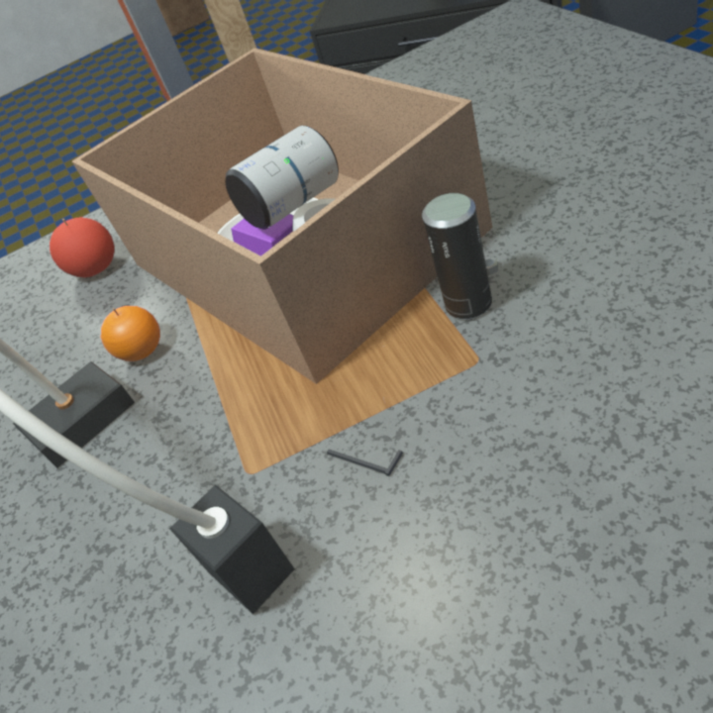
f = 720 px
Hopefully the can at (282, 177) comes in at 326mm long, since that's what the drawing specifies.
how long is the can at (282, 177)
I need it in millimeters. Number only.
125
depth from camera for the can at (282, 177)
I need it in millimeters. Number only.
774
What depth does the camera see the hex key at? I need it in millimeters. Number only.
684
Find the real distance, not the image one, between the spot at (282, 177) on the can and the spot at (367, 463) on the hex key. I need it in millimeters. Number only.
320
